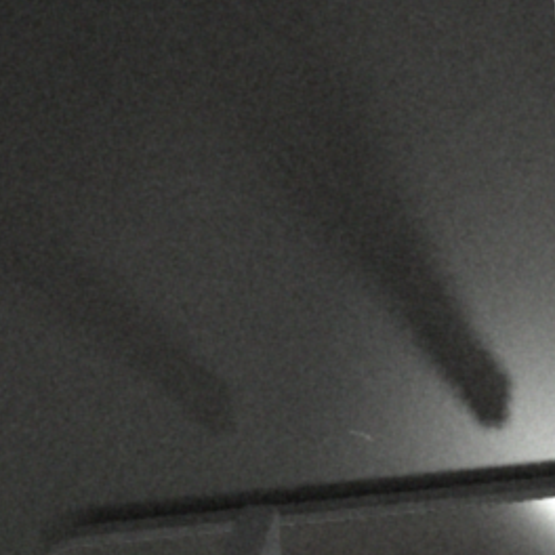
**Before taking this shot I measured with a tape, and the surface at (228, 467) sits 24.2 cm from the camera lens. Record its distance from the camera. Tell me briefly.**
The camera is 24.2 cm from the surface at (228, 467).

